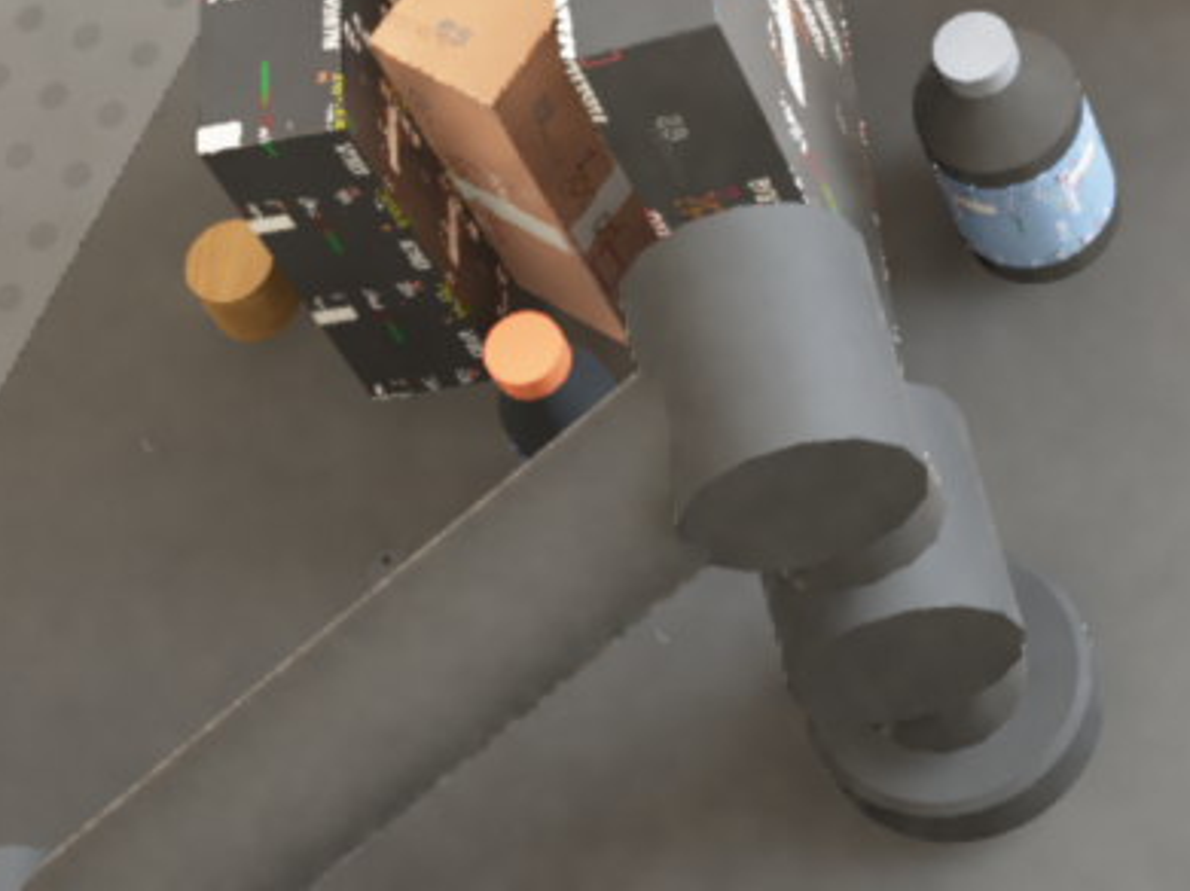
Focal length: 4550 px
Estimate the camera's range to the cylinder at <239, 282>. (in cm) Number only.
190
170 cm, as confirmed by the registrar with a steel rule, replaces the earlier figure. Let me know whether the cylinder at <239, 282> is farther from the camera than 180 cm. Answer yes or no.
no
